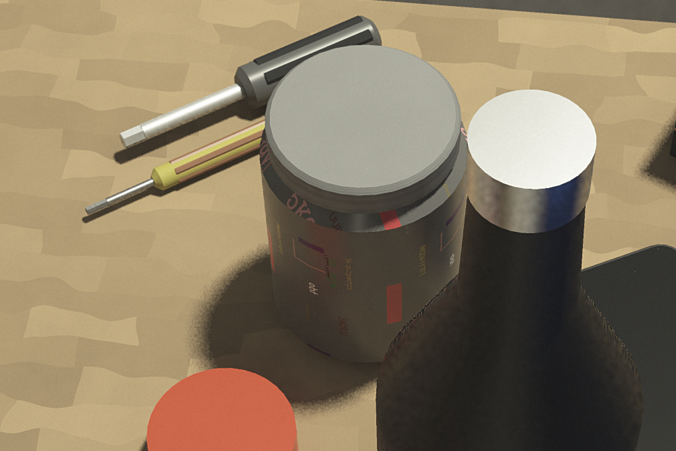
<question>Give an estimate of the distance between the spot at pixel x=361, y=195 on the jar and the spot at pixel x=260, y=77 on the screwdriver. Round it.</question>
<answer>0.17 m</answer>
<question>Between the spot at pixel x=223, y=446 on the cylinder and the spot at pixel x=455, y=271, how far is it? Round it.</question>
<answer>0.12 m</answer>
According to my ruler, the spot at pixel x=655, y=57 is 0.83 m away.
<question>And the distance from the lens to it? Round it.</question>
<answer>0.83 m</answer>
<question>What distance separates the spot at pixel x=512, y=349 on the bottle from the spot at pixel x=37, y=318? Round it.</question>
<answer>0.34 m</answer>
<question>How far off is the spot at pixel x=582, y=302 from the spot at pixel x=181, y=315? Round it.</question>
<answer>0.31 m</answer>
